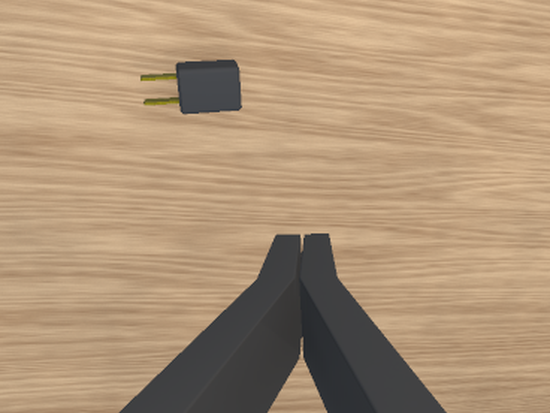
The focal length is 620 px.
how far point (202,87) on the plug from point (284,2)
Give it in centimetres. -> 6.2 cm
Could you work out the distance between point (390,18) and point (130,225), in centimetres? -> 18.6 cm
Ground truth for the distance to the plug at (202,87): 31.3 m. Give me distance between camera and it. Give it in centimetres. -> 31.3 m can't be right. It looks like about 31.3 cm.
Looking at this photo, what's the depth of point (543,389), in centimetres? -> 48.8 cm
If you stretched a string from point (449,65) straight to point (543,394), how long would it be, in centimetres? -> 30.3 cm
